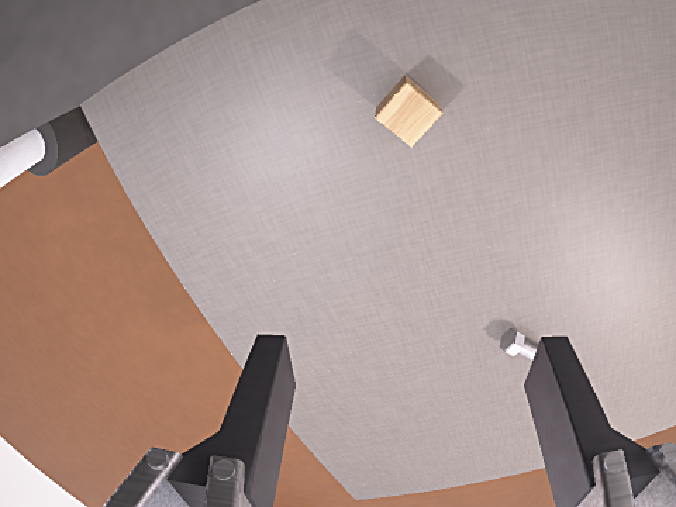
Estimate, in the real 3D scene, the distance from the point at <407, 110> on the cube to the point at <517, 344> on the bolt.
Approximately 33.8 cm
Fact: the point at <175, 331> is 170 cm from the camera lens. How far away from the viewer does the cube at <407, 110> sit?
Approximately 35.2 cm
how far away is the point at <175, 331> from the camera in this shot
170 cm
